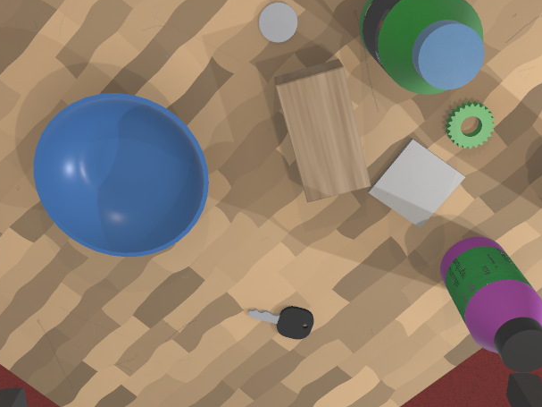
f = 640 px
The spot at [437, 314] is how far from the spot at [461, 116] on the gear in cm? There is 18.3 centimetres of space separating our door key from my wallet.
15.5
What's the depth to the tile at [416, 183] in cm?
43.9
